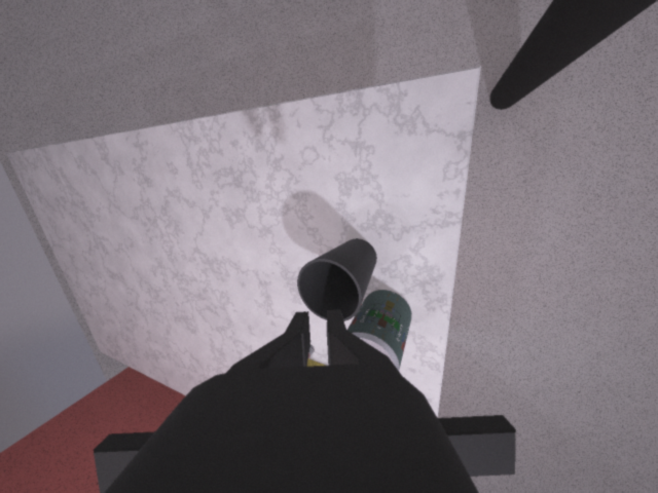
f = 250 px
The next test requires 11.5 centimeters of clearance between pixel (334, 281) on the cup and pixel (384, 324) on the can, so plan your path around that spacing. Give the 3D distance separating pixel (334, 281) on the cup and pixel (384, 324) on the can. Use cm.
8.7 centimeters
